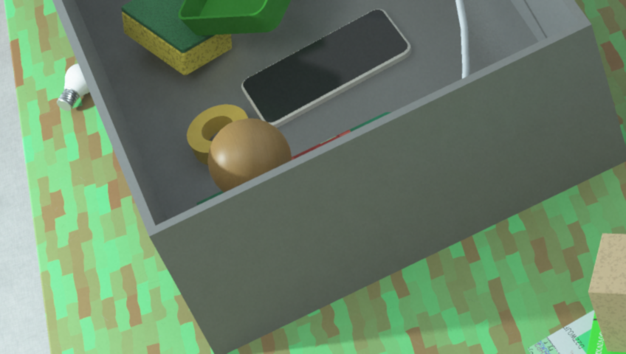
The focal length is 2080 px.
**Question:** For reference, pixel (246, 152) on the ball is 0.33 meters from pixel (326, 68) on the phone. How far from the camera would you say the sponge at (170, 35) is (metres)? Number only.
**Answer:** 2.58

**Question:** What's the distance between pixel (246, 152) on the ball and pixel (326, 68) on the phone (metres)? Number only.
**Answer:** 0.33

